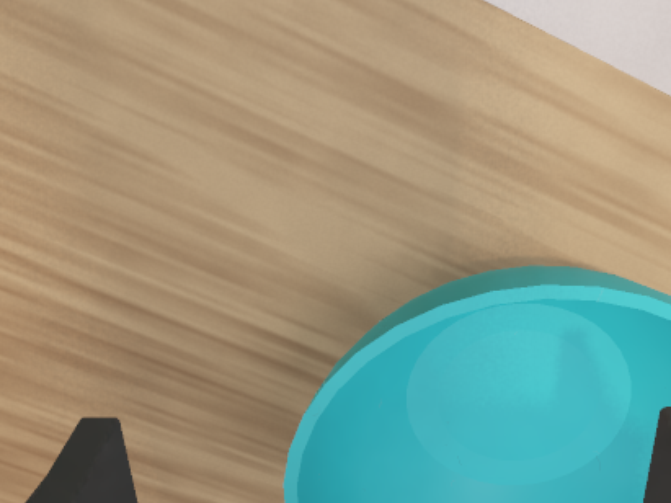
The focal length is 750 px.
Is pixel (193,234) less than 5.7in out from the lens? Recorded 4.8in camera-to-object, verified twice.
Yes
